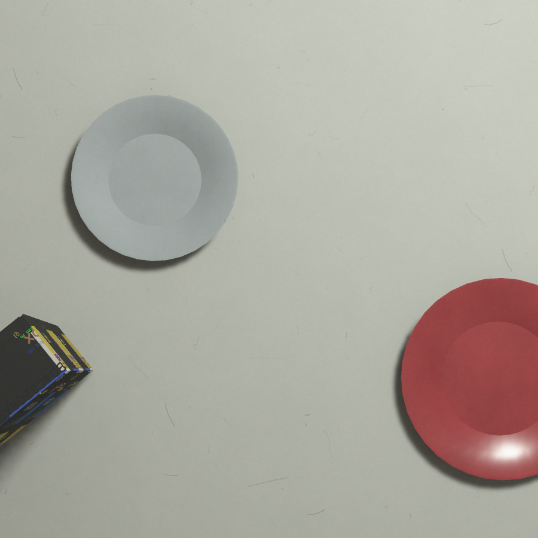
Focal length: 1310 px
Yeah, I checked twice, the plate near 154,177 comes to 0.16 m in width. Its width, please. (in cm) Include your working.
Actual size ≈ 16.0 cm (given)
So the width is 16.0 cm.
